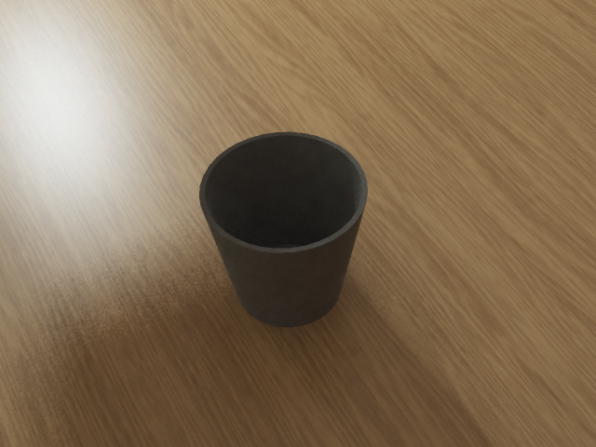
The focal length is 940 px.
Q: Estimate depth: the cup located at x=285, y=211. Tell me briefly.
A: The cup located at x=285, y=211 sits about 22.3 inches away.
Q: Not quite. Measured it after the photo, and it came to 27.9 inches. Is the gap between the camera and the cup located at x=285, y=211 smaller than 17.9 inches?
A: no
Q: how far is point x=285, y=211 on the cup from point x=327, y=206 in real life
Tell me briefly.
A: 1.4 inches
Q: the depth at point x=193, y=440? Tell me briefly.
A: 24.4 inches from the camera.
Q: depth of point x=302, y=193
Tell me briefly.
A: It's 27.4 inches away.
